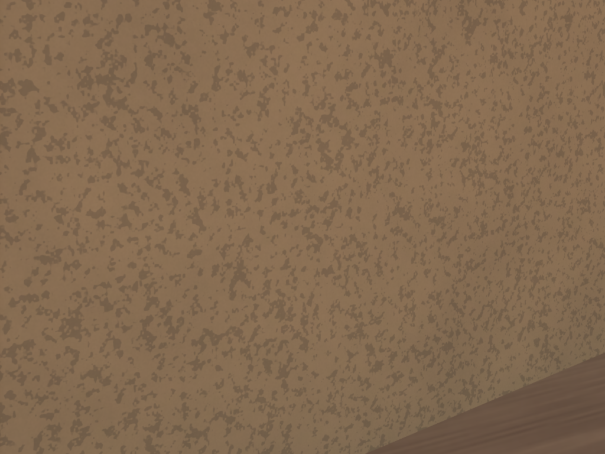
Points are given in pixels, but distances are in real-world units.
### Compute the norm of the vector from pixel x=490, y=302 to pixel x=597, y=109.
0.097m.

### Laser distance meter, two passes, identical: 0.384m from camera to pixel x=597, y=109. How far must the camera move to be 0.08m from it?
0.304m.

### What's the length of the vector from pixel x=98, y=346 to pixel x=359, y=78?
0.119m.

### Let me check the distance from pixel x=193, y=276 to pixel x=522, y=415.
0.165m.

